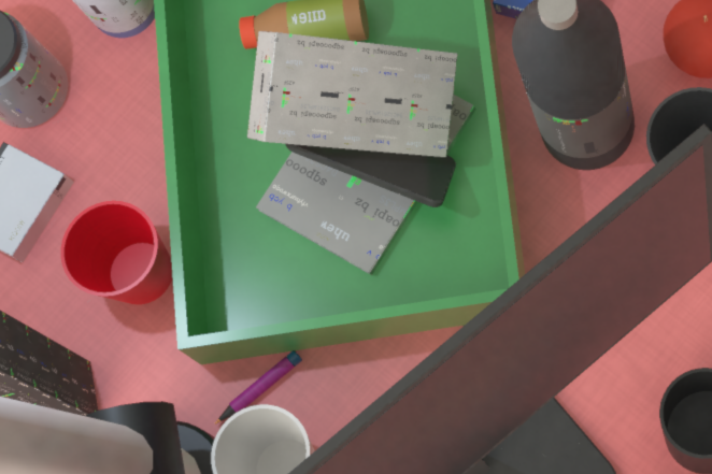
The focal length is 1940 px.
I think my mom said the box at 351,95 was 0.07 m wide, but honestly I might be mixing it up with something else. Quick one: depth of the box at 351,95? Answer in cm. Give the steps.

True size ~ 9.2 cm
Edge pixels: (346, 147), (358, 42)
Size in the image = sqrt((358 - 346)**2 + (147 - 42)**2) = 106 px
Depth = focal length * true size / size in the image = 1940 * 9.2 / 106 = 168.4 cm
